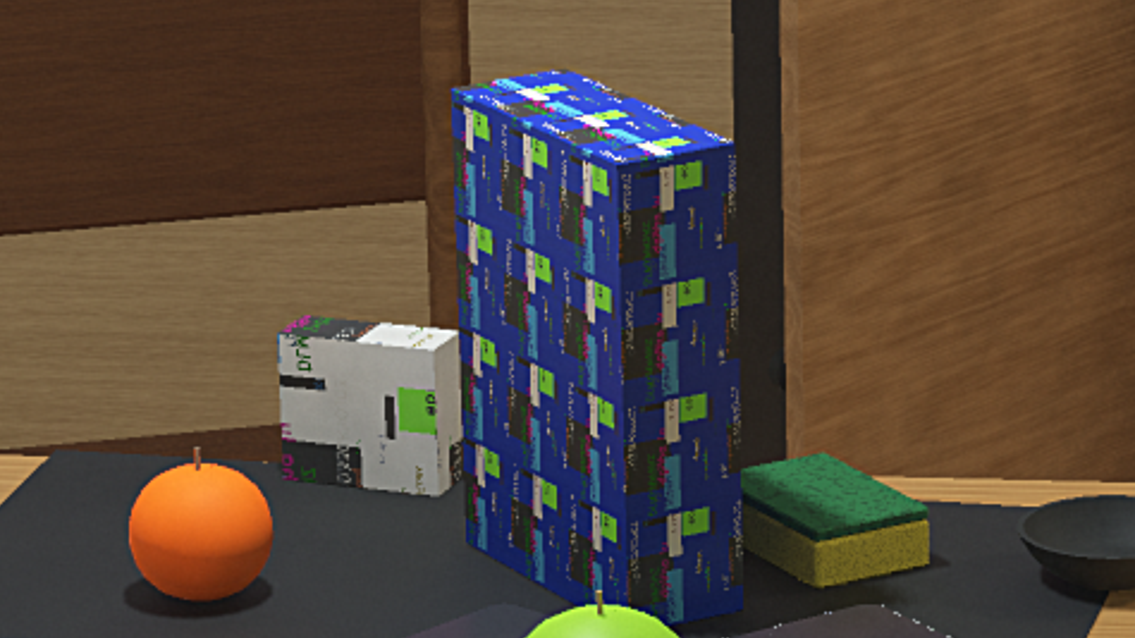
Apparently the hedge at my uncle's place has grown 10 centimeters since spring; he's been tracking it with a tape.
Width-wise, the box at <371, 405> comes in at 9 centimeters.
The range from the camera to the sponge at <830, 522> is 291 centimeters.
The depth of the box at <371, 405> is 304 centimeters.
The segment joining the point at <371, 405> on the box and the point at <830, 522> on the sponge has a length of 26 centimeters.
